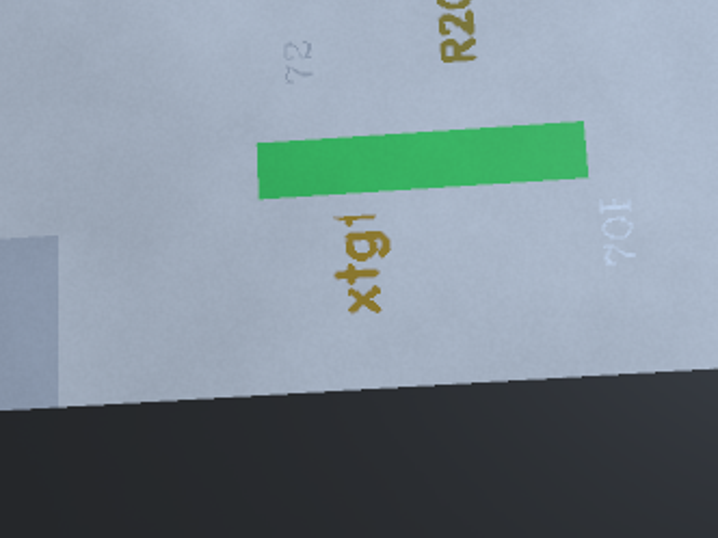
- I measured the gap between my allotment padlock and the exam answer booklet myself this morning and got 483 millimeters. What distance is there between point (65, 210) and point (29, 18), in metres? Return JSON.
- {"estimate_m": 0.039}
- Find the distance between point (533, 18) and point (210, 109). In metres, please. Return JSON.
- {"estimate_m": 0.062}
